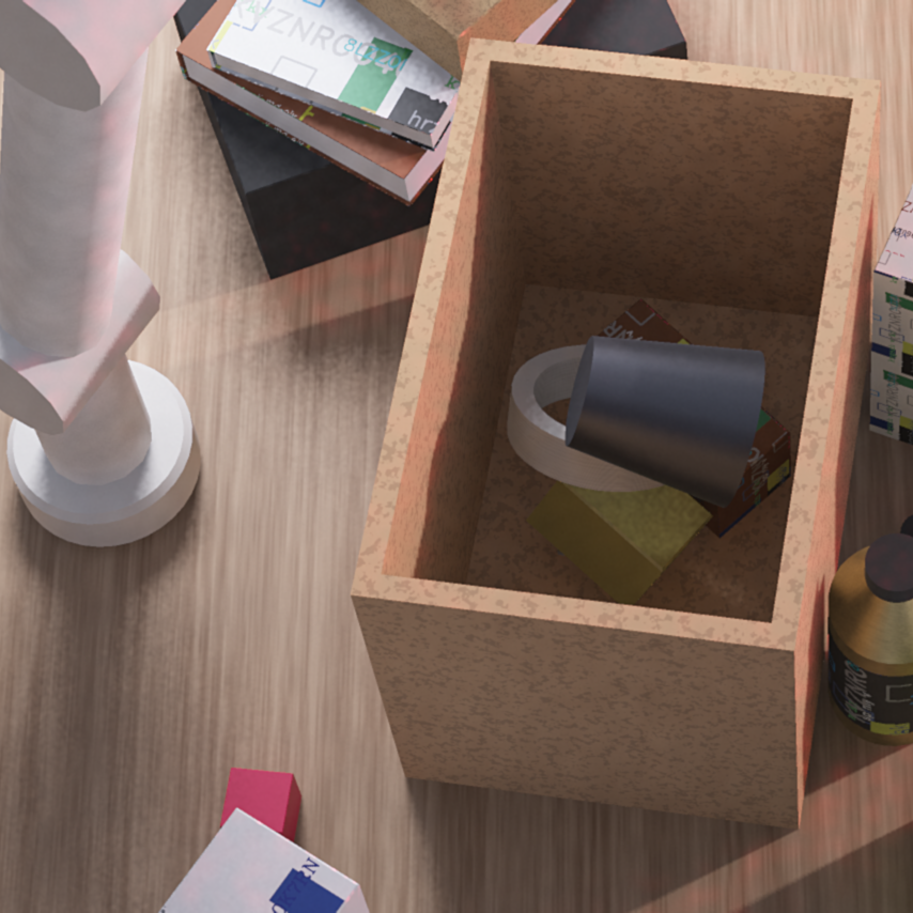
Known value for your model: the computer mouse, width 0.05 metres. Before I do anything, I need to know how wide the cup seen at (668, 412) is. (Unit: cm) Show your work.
Distance ~ 161.1 cm
Endpoints: (573, 387), (754, 432)
Apparent span = sqrt((754 - 573)**2 + (432 - 387)**2) = 187 px
Focal length ~ 3410 px
True span = distance * apparent span / focal length = 161.1 * 187 / 3410 = 8.8 cm
